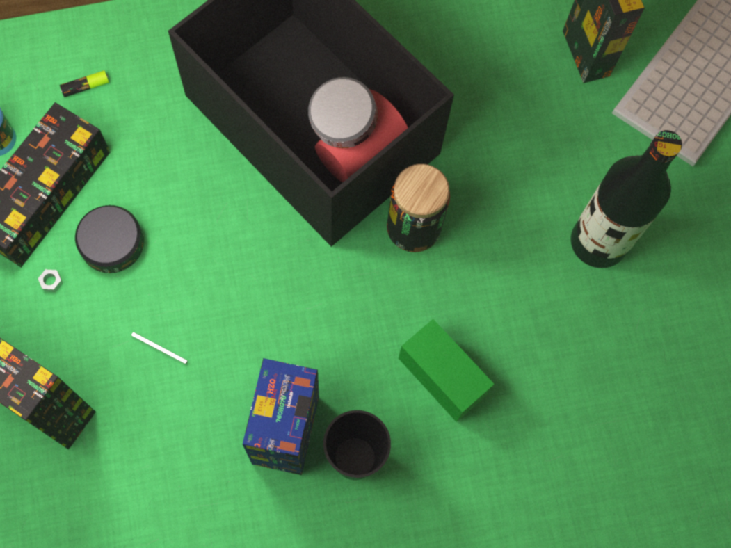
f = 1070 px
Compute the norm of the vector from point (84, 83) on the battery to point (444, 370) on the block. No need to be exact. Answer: 63 centimetres
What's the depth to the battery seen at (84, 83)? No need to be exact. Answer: 145 centimetres
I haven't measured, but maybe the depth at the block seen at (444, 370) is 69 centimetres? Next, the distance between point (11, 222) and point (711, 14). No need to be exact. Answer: 100 centimetres
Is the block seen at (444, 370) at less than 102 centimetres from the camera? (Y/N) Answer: N
